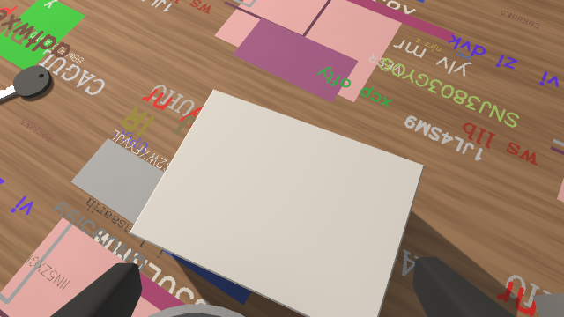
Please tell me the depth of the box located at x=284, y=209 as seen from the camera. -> 17.2 cm
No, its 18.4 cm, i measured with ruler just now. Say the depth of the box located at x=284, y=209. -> 18.4 cm
